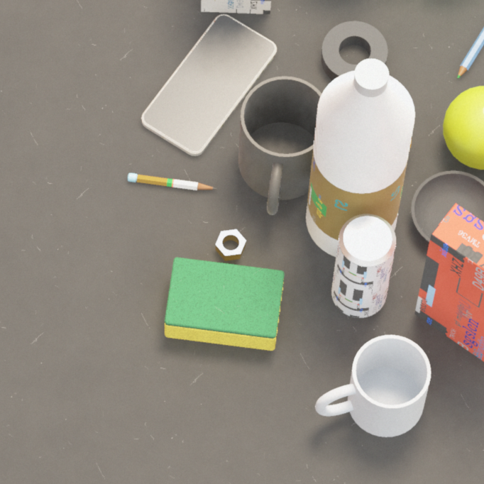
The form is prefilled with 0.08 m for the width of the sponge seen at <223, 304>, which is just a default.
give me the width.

0.11 m

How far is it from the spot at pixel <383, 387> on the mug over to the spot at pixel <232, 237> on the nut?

0.21 m

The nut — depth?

2.88 m

